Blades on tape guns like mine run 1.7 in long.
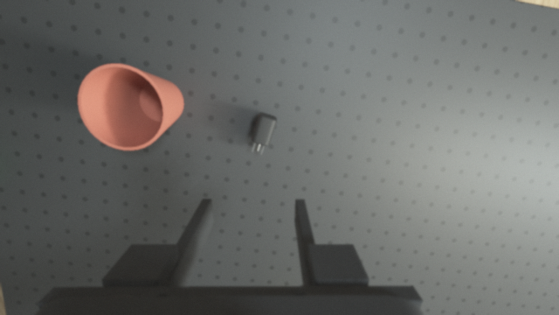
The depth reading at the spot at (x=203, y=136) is 15.1 in.
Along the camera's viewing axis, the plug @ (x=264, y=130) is 13.6 in out.
